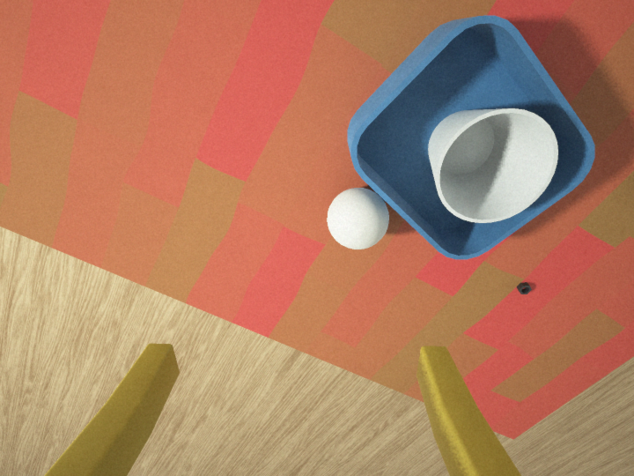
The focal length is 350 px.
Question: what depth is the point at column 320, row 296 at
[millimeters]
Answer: around 432 millimeters

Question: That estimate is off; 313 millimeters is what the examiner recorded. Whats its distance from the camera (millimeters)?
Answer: 313 millimeters

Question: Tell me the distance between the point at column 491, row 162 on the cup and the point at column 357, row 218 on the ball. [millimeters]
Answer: around 101 millimeters

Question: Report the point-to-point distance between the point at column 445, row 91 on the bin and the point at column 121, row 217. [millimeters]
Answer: around 255 millimeters

